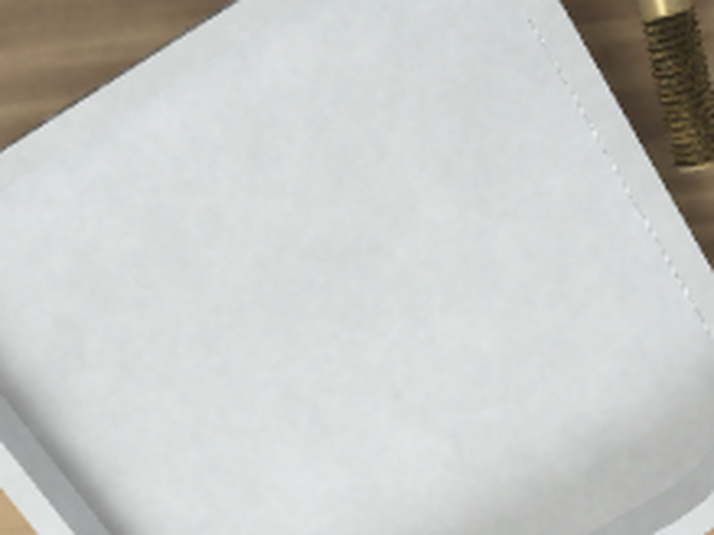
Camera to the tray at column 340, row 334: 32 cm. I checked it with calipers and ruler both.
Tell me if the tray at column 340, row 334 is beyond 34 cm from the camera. nope
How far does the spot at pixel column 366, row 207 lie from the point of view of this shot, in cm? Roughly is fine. Depth: 31 cm.
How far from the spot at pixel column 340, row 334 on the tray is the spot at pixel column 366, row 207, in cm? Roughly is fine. It comes to 3 cm.
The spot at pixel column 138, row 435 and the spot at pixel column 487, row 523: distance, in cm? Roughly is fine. 9 cm
